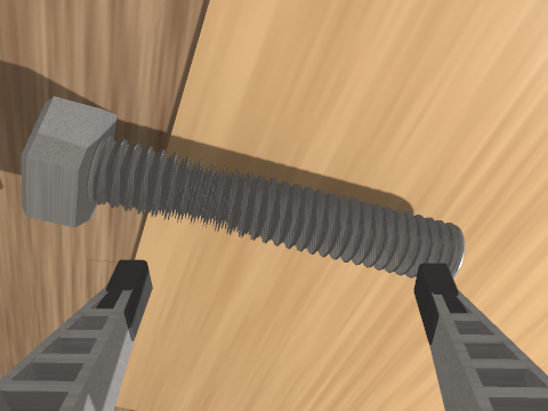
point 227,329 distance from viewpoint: 19 cm
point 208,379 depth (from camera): 21 cm
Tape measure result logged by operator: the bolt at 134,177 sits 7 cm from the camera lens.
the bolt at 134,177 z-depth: 7 cm
